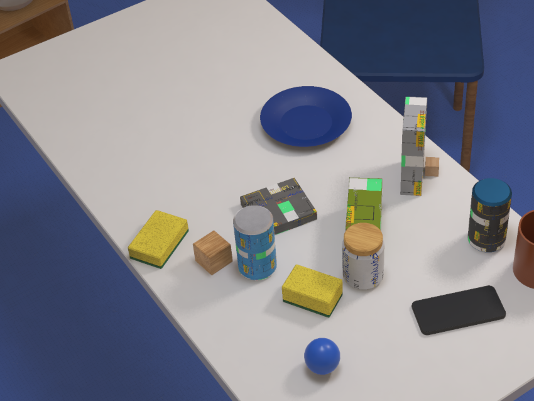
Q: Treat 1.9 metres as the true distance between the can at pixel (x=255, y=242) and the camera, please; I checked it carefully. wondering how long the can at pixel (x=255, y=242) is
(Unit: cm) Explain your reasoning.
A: Depth ≈ 190.0 cm (given)
Edges: (251, 205), (258, 280)
Span in pixels = √((258 - 251)² + (280 - 205)²) = 75 px
Focal length ≈ 1120 px
Actual span = depth · span in pixels / focal length = 190.0 · 75 / 1120 = 12.7 cm
